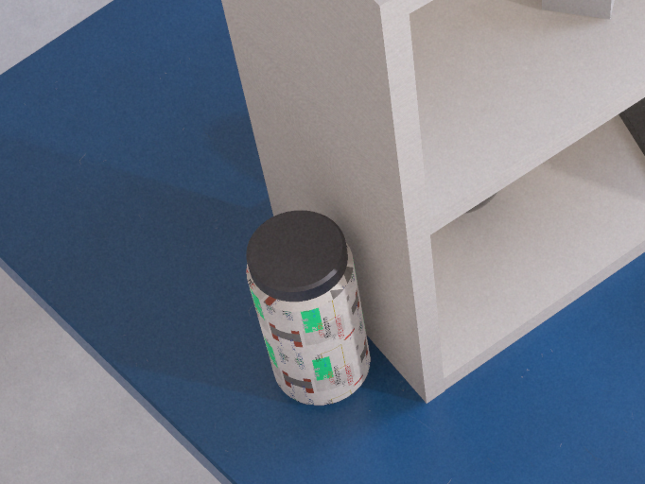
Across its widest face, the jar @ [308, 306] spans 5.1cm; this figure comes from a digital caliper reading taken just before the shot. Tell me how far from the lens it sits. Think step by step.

Real span = 5.1 cm (given)
Edges: (258, 316), (359, 298)
Span in the image = √((359 − 258)² + (316 − 298)²) = 103 px
Focal length ≈ 1460 px
Depth = focal length × real span ÷ span in the image = 1460 × 5.1 ÷ 103 = 72.3 cm
